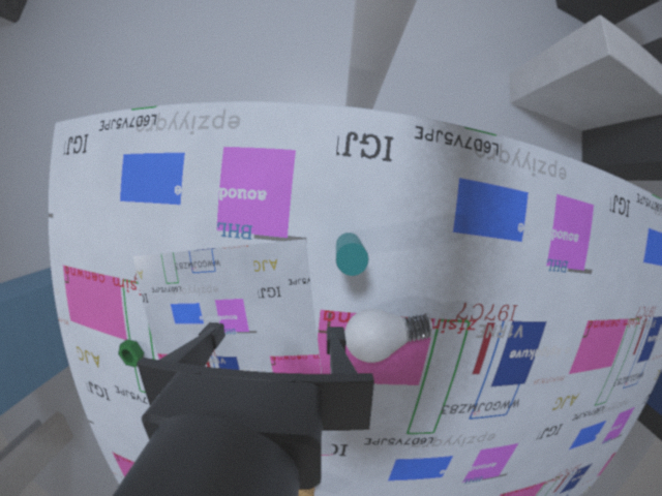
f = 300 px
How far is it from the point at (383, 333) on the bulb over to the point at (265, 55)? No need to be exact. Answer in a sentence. Measured point to point, the point at (383, 333) on the bulb and the point at (265, 55) are 49 inches apart.
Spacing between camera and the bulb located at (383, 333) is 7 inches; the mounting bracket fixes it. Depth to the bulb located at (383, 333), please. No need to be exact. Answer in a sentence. The distance between the lens and the bulb located at (383, 333) is 7 inches.
